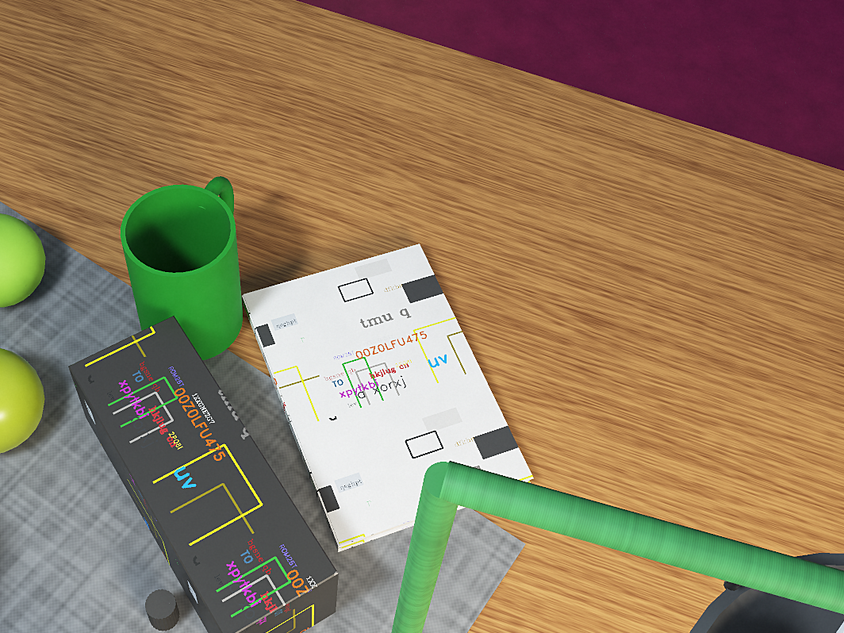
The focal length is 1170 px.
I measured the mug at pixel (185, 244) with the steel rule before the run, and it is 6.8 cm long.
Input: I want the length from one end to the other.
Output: That's given as 6.8 cm.
